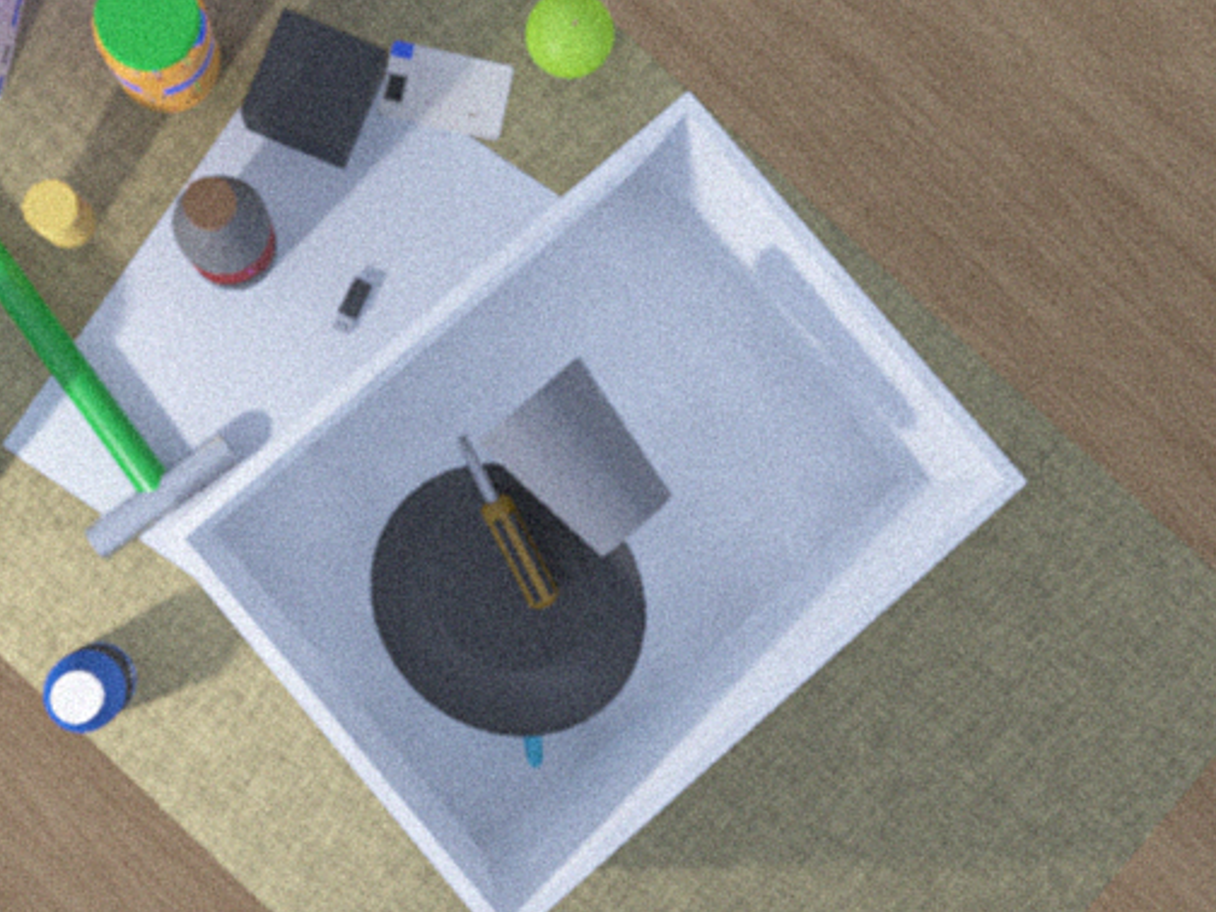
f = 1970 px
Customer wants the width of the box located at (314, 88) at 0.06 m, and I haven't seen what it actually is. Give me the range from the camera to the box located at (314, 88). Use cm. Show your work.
Actual size ~ 7.6 cm
Endpoints: (260, 66), (367, 110)
Size in the image = sqrt((367 - 260)**2 + (110 - 66)**2) = 116 px
Depth = focal length * actual size / size in the image = 1970 * 7.6 / 116 = 129.1 cm
